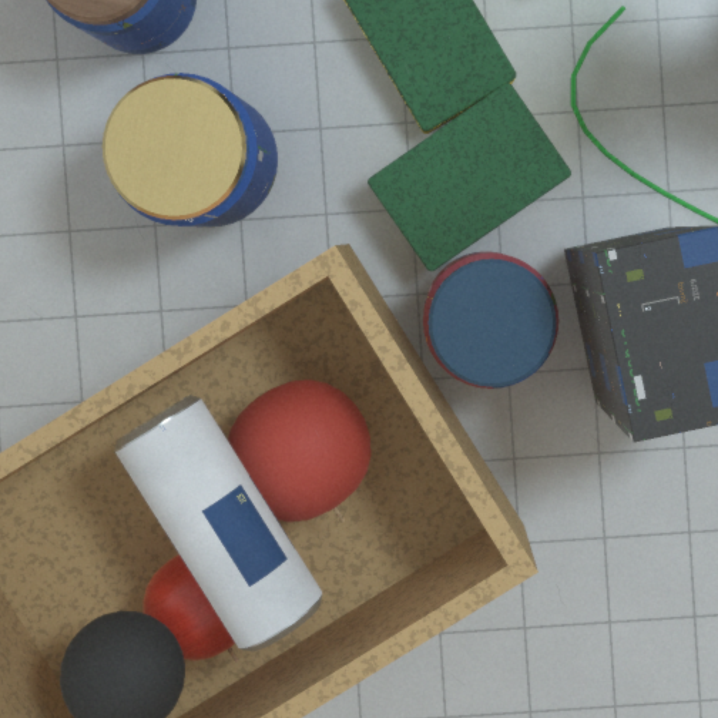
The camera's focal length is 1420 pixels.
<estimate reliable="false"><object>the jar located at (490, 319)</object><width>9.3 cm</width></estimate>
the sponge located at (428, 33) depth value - 82 cm
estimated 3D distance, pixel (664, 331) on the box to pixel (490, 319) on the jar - 10.2 cm
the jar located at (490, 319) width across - 7.1 cm
